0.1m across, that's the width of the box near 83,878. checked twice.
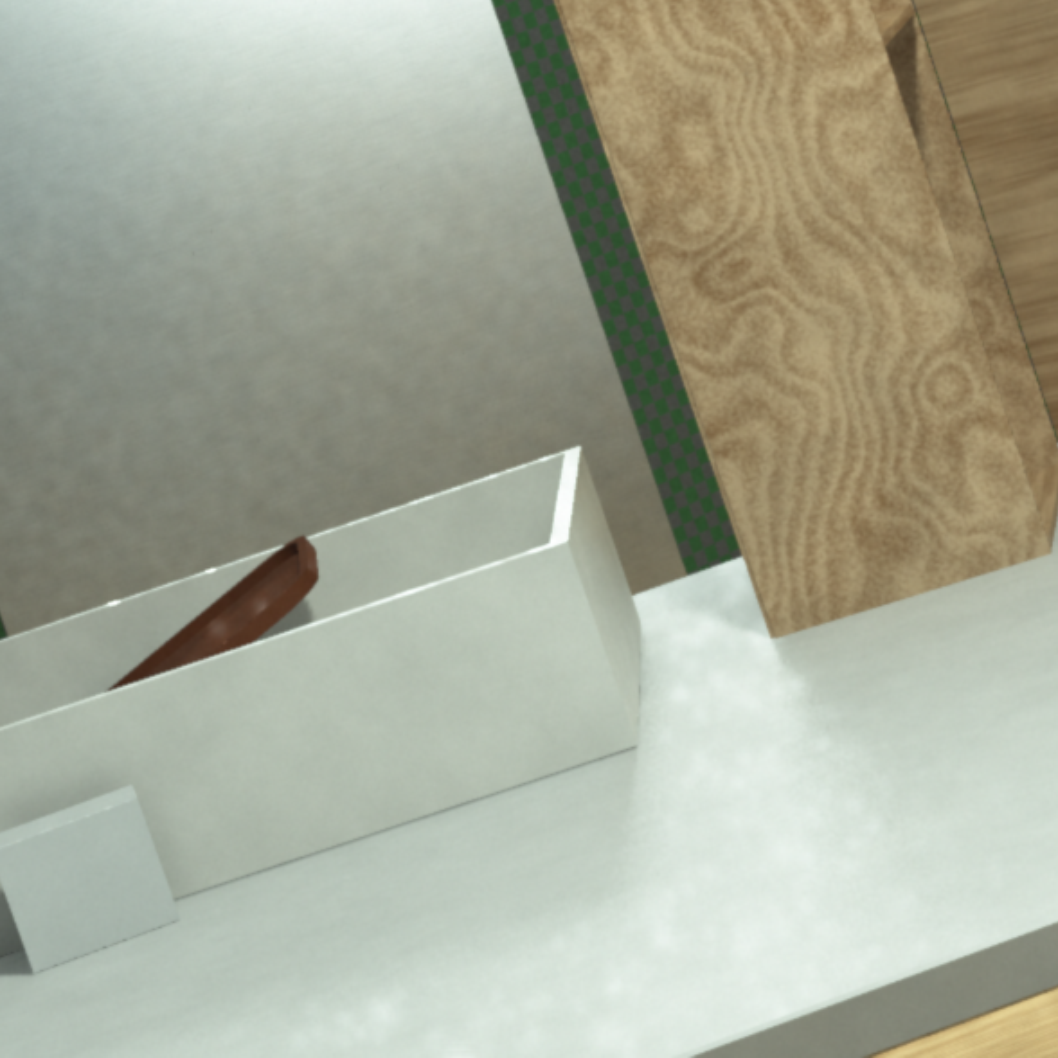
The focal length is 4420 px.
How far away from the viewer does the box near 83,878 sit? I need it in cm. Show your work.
Actual size = 10.0 cm (your figure)
Edge pixels: (9, 906), (154, 853)
Apparent size = √((154 - 9)² + (906 - 853)²) = 154 px
Distance from the camera = focal length × actual size / apparent size = 4420 × 10.0 / 154 = 287.0 cm
